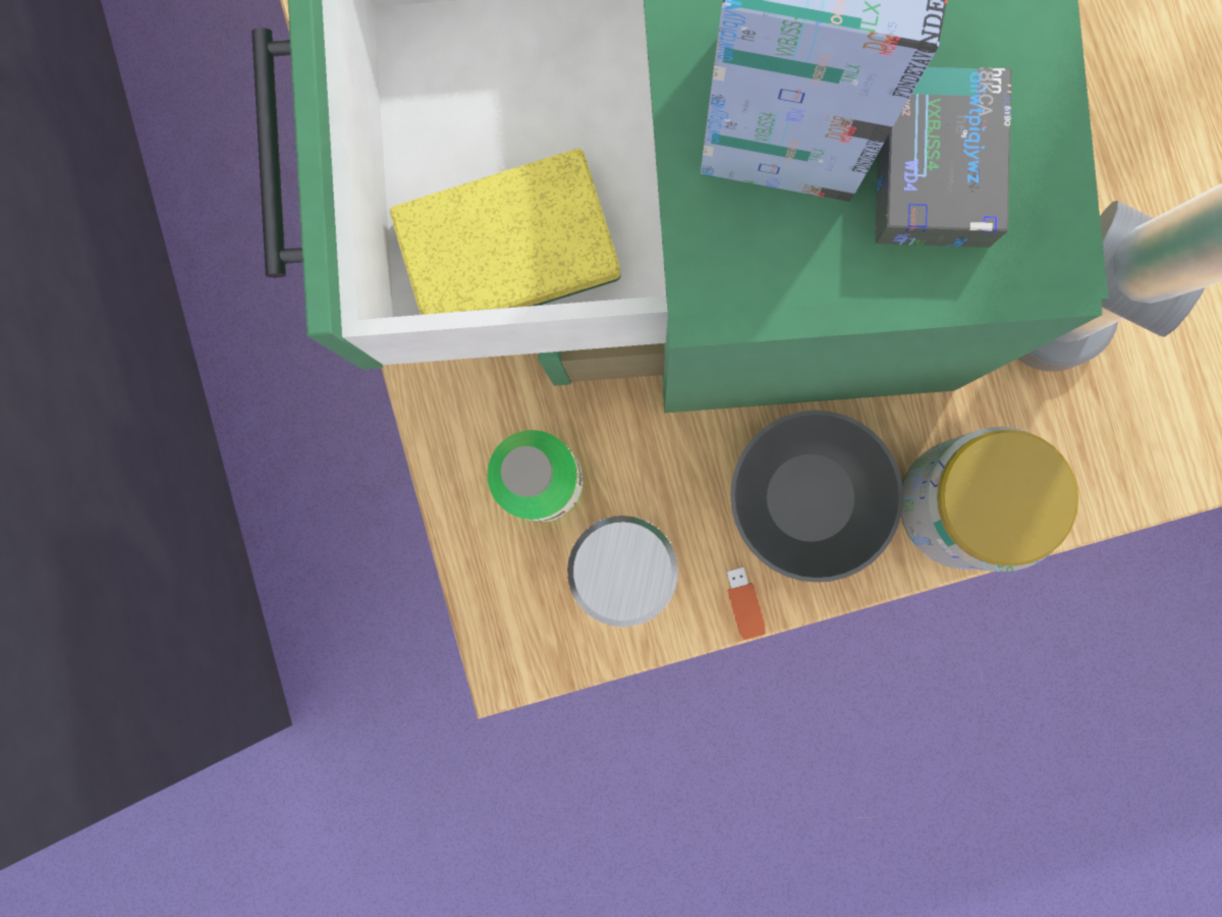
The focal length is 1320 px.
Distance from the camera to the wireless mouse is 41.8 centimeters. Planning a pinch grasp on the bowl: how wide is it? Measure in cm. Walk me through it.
Distance from the camera ≈ 87.2 cm
Opposite edges: (756, 435), (878, 557)
Span in the image = sqrt((878 - 756)^2 + (557 - 435)^2) = 173 px
Real span = distance from the camera * span in the image / focal length = 87.2 * 173 / 1320 = 11.4 cm
